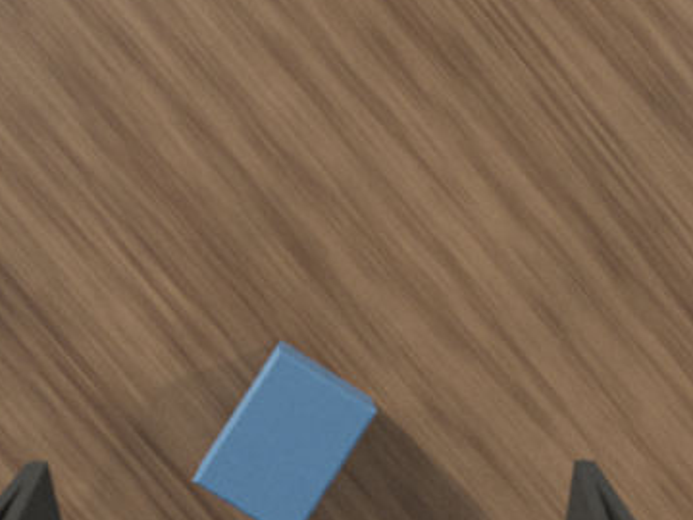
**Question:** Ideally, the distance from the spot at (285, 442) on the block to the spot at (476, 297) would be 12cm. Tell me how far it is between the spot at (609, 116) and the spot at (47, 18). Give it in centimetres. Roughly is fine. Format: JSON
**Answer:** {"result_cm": 19}

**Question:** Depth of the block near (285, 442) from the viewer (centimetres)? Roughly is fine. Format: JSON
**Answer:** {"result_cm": 25}

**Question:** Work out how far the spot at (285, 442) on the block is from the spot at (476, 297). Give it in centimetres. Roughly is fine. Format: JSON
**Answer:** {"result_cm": 8}

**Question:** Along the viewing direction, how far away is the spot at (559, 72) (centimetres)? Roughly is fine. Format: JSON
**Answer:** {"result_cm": 28}

